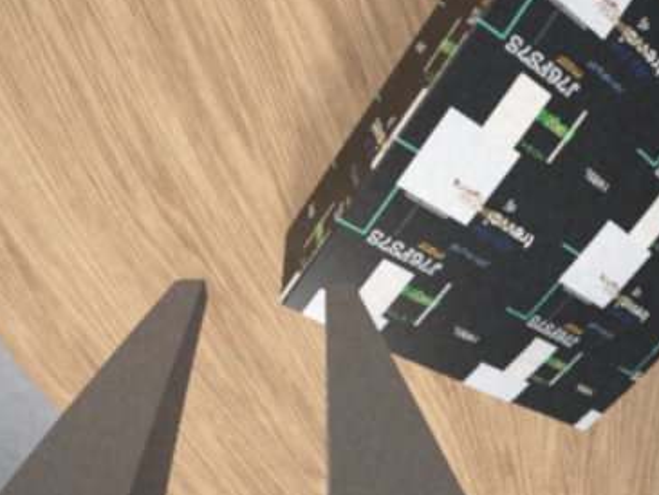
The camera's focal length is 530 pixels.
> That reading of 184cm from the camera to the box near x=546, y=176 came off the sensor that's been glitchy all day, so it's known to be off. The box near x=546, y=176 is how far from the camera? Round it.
Its depth is about 13cm.
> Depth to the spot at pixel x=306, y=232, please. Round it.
Estimated at 16cm.
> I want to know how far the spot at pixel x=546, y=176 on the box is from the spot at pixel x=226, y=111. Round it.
It comes to 10cm.
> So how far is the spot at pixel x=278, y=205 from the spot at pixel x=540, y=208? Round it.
Approximately 9cm.
